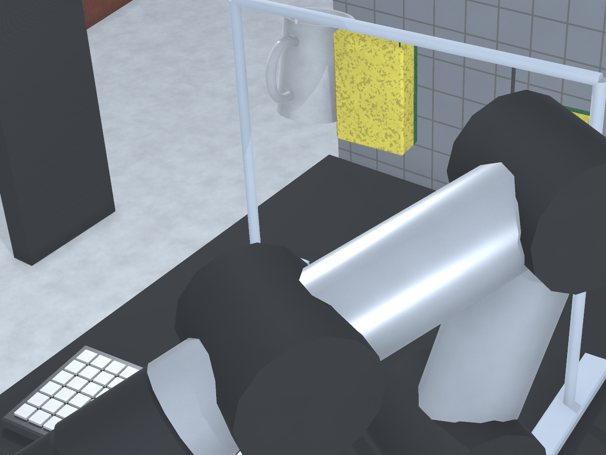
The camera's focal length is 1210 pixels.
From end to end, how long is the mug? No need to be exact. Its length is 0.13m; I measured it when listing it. The longest visible dimension of the mug is 0.13m.
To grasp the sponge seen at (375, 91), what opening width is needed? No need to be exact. Edge to edge, the sponge seen at (375, 91) spans 0.1m.
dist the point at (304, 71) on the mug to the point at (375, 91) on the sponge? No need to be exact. A straight line from the point at (304, 71) on the mug to the point at (375, 91) on the sponge would be 0.1m long.
